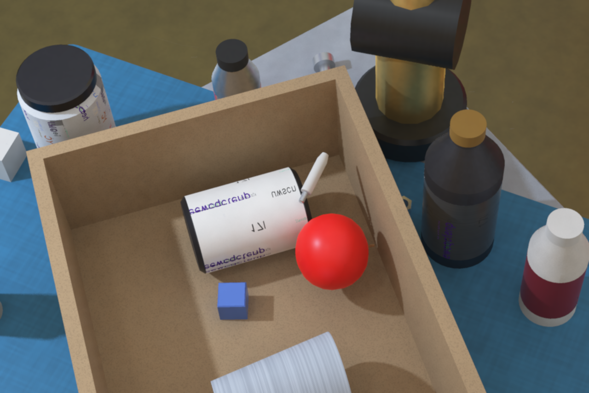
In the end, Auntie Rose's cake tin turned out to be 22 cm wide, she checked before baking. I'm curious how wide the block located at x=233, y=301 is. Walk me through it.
Distance ~ 109.0 cm
Opposite edges: (217, 301), (248, 301)
Apparent size = 248 - 217 = 31 px
Focal length ~ 1210 px
Actual size = distance * apparent size / focal length = 109.0 * 31 / 1210 = 2.8 cm
